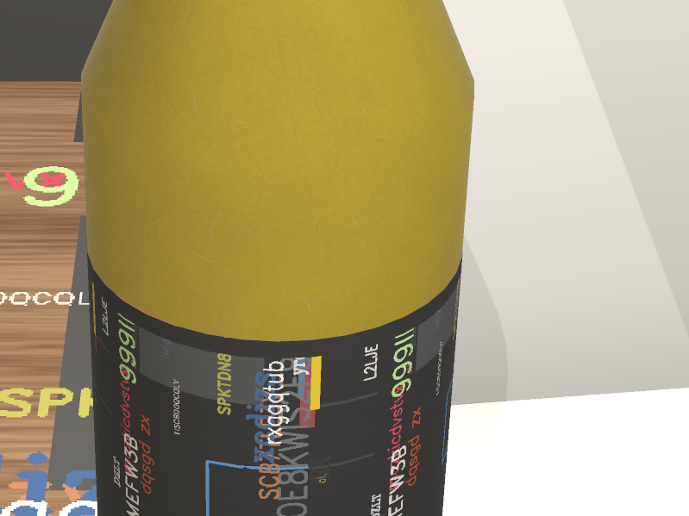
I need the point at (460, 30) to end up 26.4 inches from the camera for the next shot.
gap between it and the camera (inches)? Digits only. 20.2
